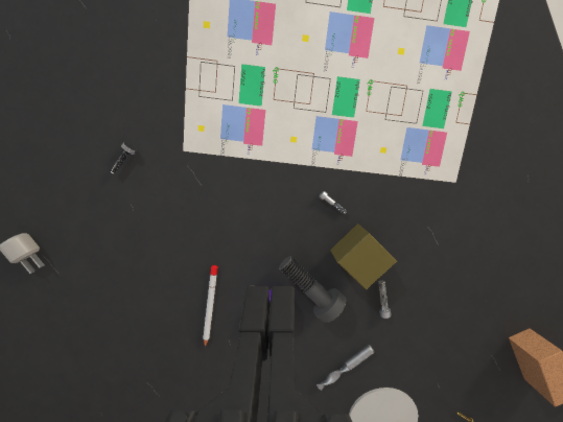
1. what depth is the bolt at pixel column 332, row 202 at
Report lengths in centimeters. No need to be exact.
~33 centimetres
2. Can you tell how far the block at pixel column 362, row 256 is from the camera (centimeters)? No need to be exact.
~31 centimetres
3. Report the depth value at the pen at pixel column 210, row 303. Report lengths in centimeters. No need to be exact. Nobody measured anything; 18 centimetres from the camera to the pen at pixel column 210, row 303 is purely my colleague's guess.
~35 centimetres
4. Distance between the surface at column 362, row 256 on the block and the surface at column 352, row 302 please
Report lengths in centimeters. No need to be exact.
~8 centimetres
